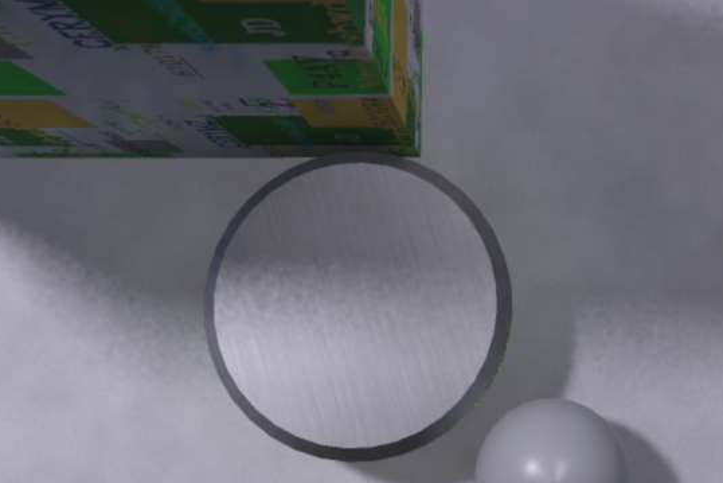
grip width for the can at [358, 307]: 8.3 centimetres
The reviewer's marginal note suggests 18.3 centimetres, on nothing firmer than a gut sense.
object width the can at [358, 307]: 8.3 centimetres
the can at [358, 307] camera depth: 28.8 centimetres
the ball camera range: 27.2 centimetres
